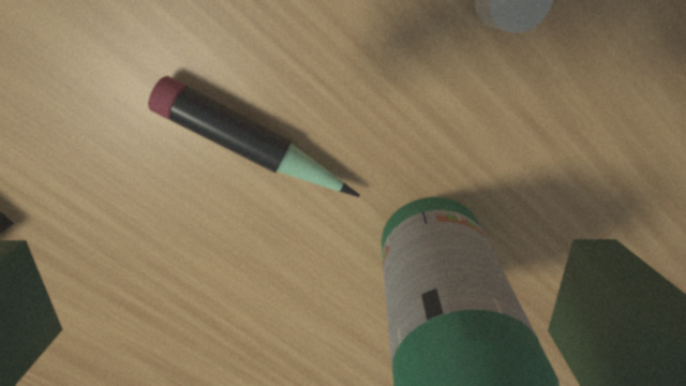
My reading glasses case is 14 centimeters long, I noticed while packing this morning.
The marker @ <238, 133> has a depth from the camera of 18.9 centimeters.
